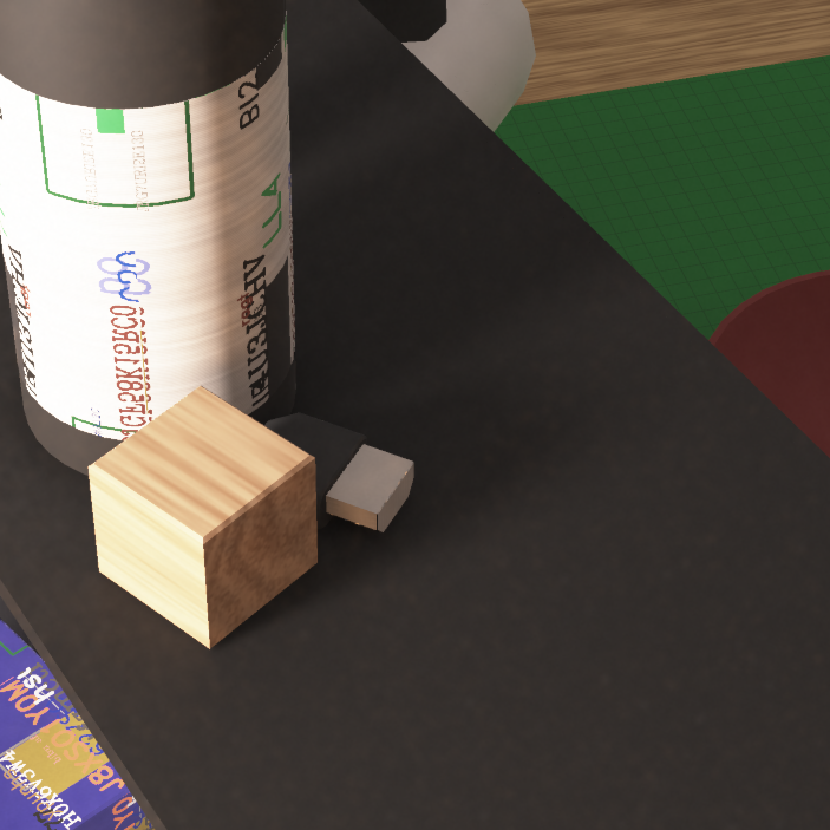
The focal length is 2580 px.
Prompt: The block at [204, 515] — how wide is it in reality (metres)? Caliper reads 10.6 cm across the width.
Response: 0.106 m

